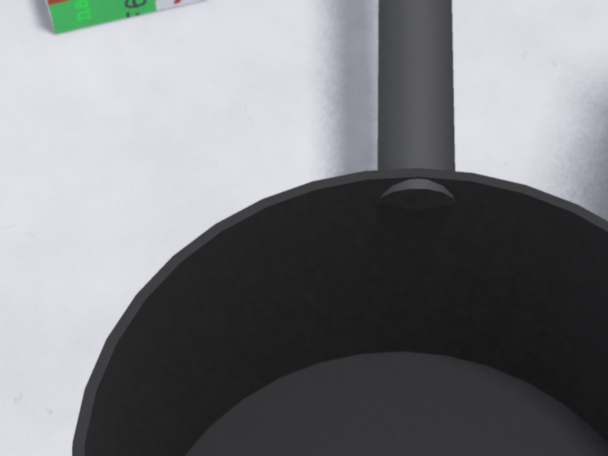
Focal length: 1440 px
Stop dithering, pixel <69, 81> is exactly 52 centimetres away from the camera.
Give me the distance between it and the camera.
52 centimetres
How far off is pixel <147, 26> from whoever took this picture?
approx. 54 centimetres
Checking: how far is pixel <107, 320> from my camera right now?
approx. 46 centimetres
